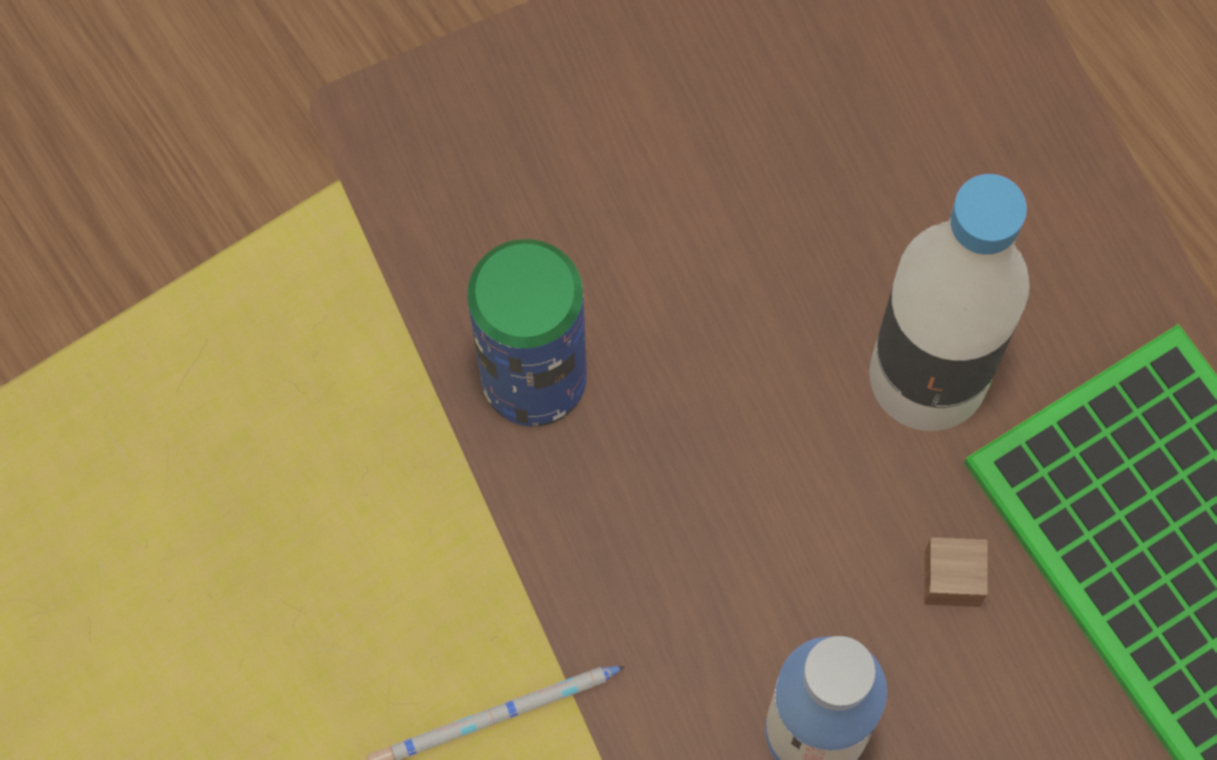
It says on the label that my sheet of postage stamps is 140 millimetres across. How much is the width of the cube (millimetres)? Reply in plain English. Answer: Maybe 30 millimetres.
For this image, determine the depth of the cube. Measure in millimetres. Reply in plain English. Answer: About 1255 millimetres from the camera.
